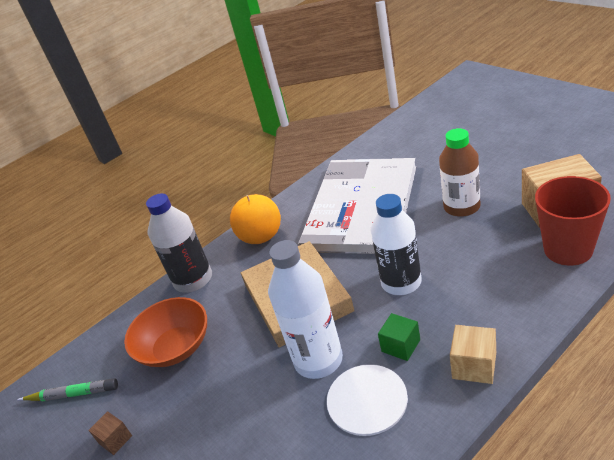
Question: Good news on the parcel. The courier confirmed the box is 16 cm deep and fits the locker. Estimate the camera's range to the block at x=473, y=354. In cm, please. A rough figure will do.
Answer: About 66 cm from the camera.

